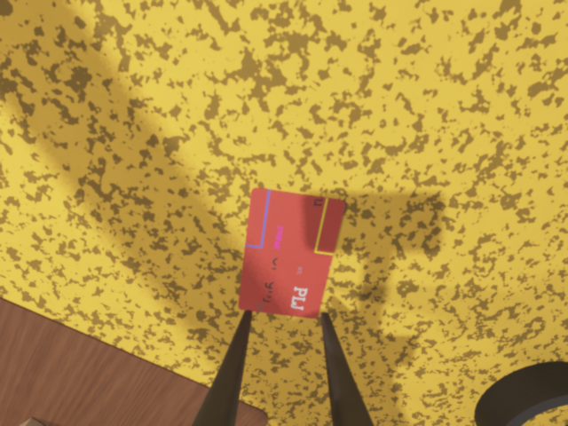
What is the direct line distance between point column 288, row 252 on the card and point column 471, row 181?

11 cm

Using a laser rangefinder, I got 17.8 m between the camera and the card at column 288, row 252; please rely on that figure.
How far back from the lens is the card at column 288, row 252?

That 17.8 m doesn't fit this picture. I'd estimate 17.8 cm.

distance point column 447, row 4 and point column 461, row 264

14 cm

